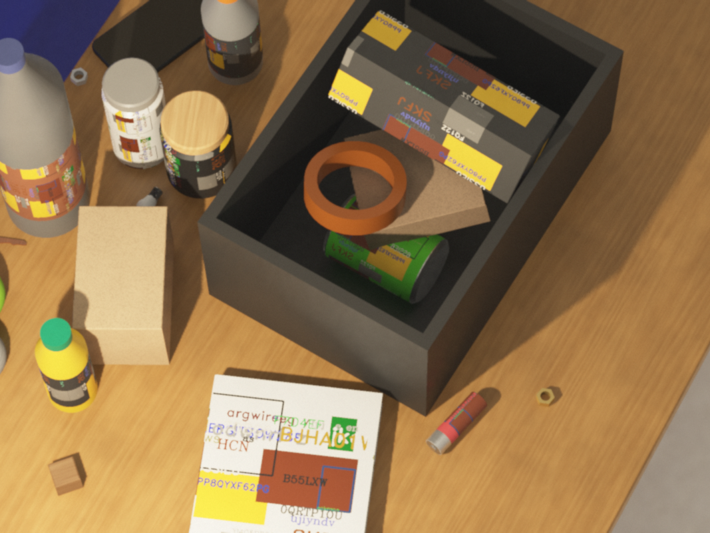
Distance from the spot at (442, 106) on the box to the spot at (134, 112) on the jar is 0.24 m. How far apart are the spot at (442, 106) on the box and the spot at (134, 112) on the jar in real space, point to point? 0.24 m
